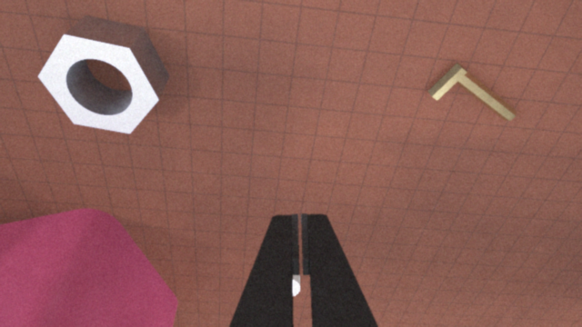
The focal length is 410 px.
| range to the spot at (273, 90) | 18.1 cm |
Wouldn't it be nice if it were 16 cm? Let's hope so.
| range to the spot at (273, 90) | 18.1 cm |
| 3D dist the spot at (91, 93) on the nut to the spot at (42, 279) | 9.2 cm |
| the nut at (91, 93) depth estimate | 16.9 cm |
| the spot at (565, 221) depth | 23.8 cm |
